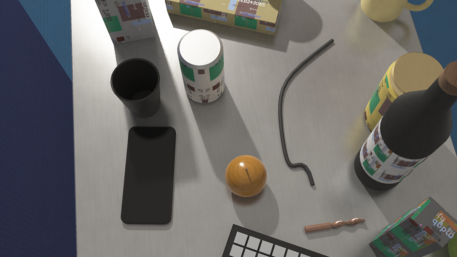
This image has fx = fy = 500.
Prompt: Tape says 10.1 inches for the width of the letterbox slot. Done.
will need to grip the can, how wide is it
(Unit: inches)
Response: 2.5 inches.

